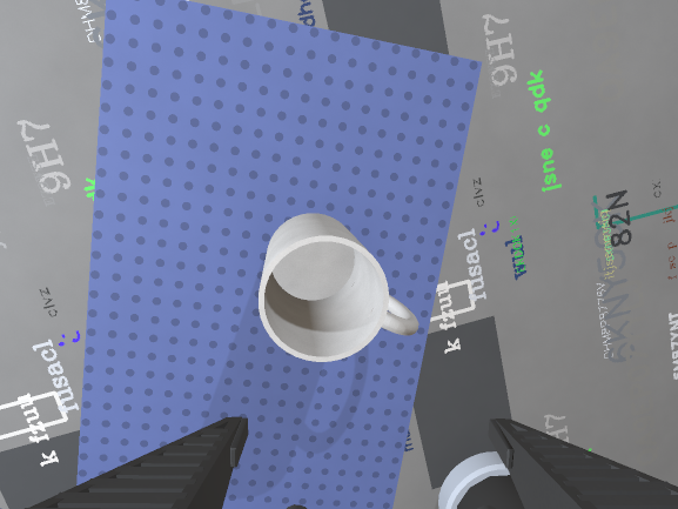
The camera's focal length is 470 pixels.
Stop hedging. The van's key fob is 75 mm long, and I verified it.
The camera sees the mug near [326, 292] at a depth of 357 mm.
